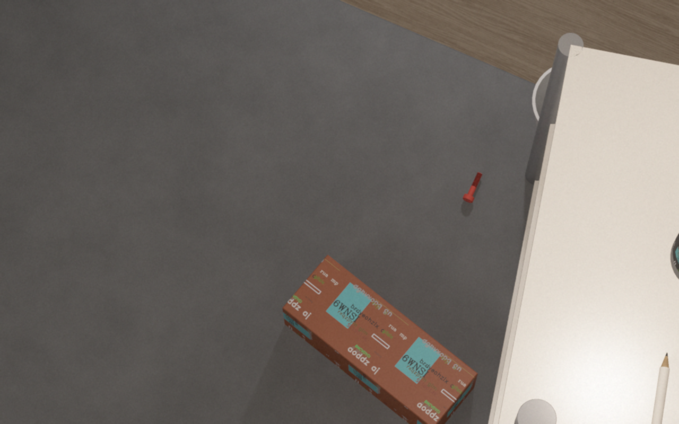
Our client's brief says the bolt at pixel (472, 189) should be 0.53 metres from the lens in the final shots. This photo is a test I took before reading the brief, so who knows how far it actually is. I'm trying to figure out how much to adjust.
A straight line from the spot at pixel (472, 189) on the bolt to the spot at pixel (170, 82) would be 0.34 metres long.
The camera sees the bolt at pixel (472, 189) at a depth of 2.22 metres.
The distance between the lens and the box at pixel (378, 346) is 2.11 metres.
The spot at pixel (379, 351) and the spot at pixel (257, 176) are 0.25 metres apart.
